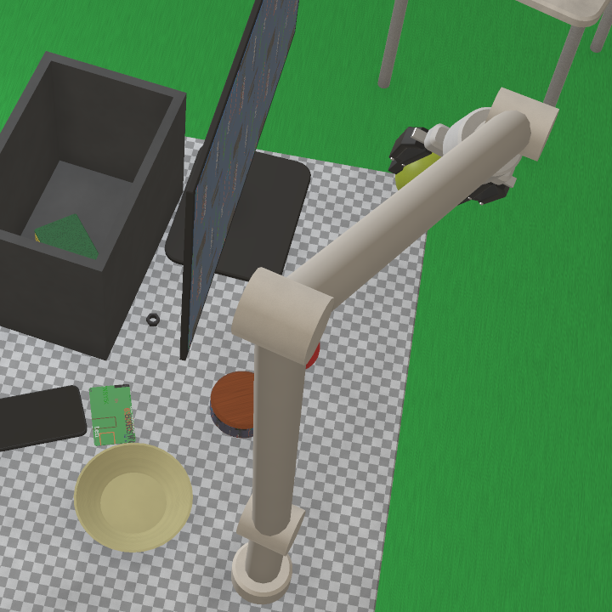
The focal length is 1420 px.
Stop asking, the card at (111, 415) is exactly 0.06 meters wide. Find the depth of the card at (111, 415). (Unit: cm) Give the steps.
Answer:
Real span: about 6.0 cm (from the question)
Edges: (92, 416), (132, 412)
Span in pixels = sqrt((132 - 92)^2 + (416 - 412)^2) = 40 px
Distance = focal length * real span / span in pixels = 1420 * 6.0 / 40 = 213.0 cm
